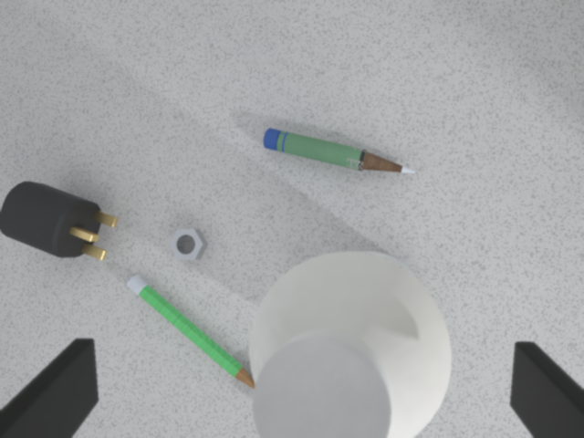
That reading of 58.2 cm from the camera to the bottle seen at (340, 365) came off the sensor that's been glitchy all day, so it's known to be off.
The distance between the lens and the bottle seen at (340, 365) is 11.2 cm.
